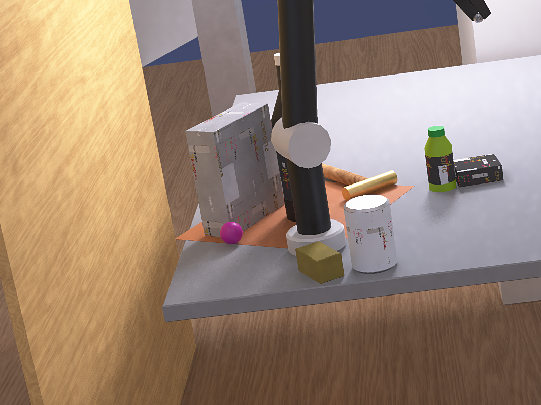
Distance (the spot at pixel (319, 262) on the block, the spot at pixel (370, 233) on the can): 0.09 m
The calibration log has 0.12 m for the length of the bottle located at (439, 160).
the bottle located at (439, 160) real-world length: 0.12 m
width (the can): 0.07 m
